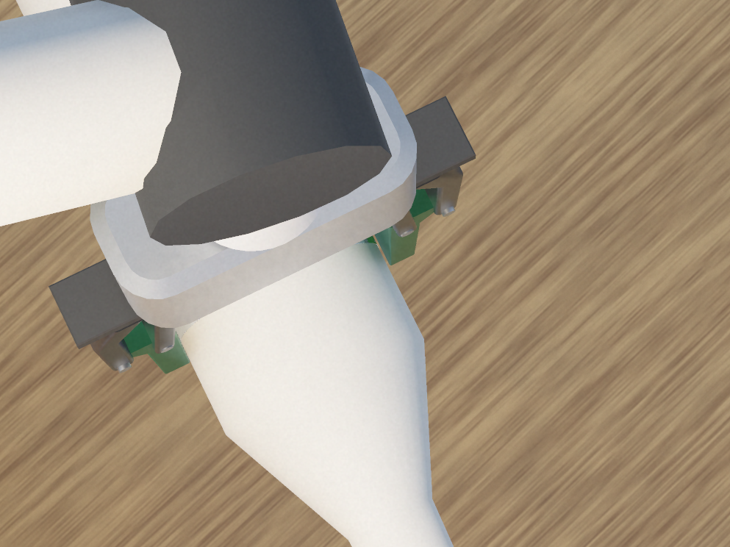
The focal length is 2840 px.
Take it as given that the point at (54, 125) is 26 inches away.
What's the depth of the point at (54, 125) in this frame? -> I'll go with the given 26 inches.
